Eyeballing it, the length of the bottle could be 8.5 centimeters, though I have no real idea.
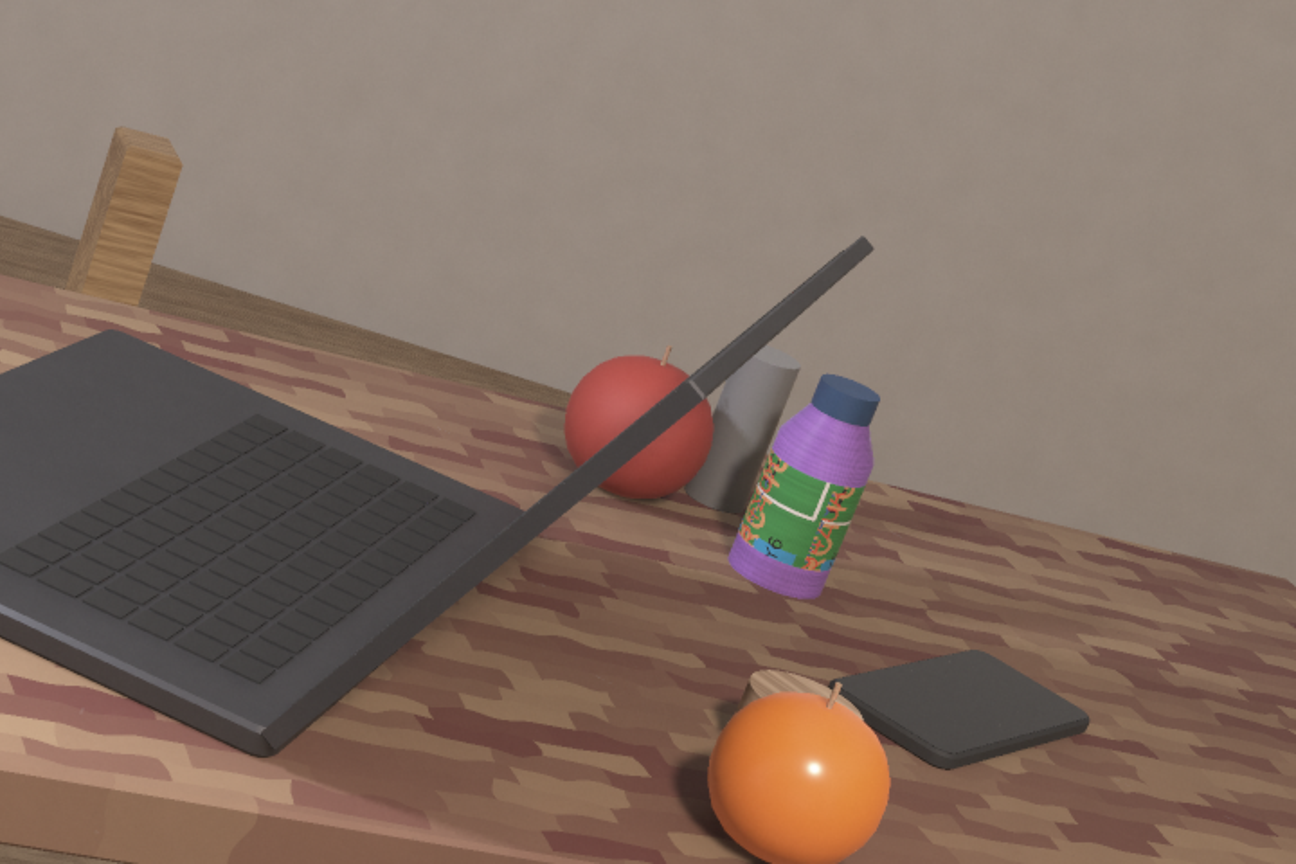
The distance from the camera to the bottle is 134.3 centimeters.
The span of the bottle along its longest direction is 10.6 centimeters.
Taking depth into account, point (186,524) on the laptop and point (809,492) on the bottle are 33.2 centimeters apart.
